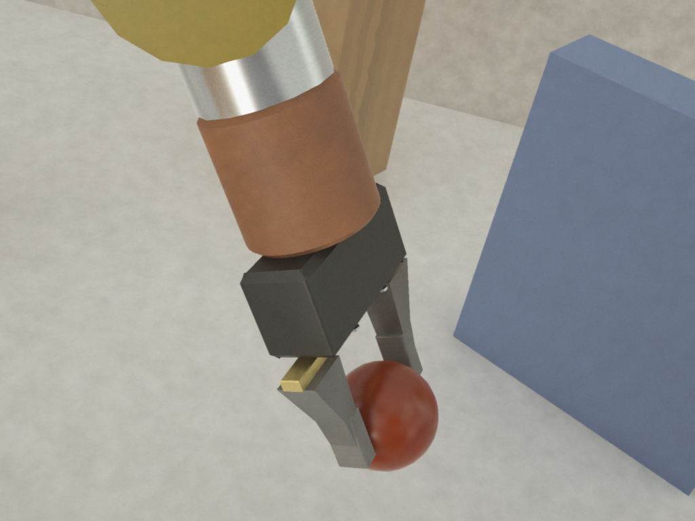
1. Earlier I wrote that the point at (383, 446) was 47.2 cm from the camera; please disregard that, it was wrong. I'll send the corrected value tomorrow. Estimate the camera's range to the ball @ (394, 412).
40.1 cm
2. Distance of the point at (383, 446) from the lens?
40.2 cm
